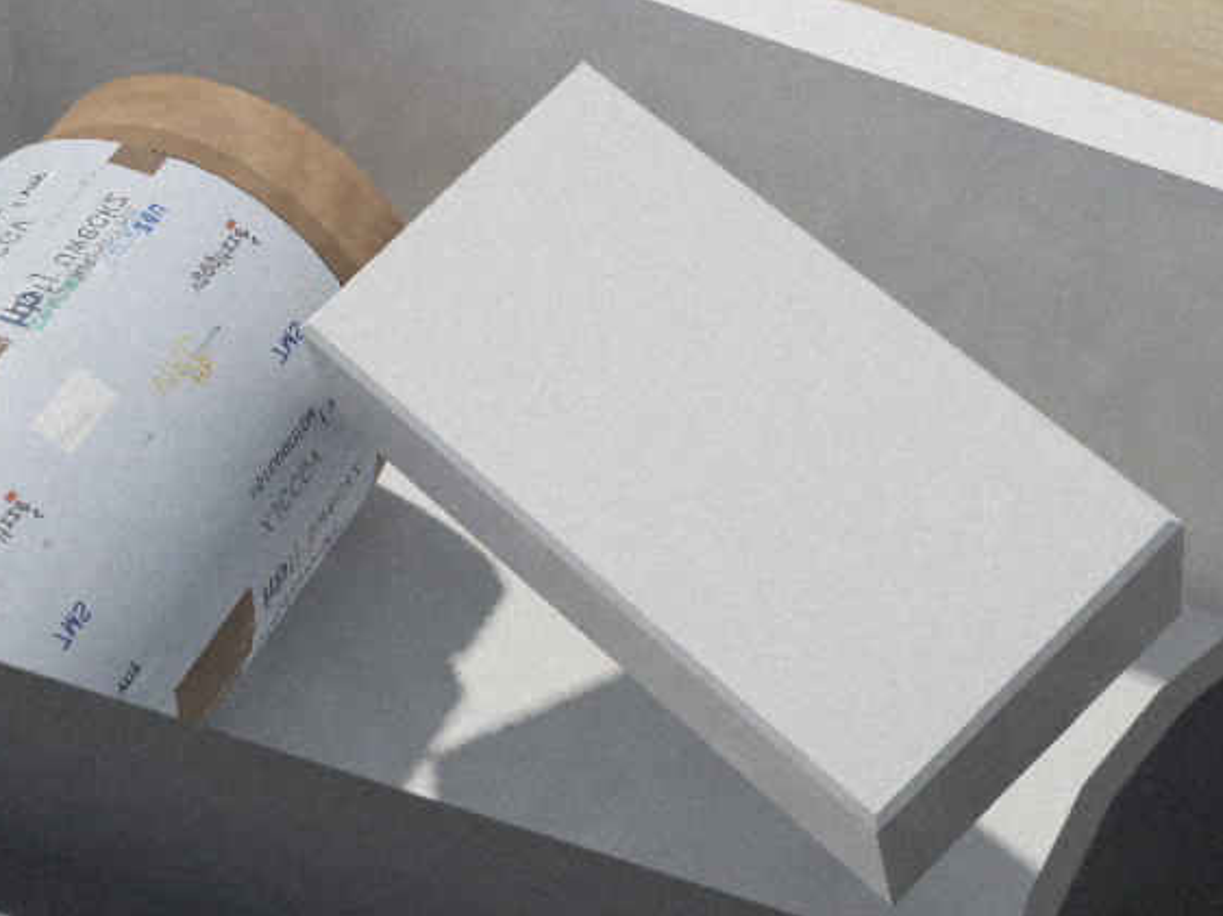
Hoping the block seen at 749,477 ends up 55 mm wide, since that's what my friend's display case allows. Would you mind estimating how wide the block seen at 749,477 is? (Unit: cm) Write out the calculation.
Depth ≈ 37.0 cm
Edges: (591, 638), (891, 299)
Apparent span = √((891 - 591)² + (638 - 299)²) = 453 px
Focal length ≈ 3240 px
Physical span = depth · apparent span / focal length = 37.0 · 453 / 3240 = 5.2 cm
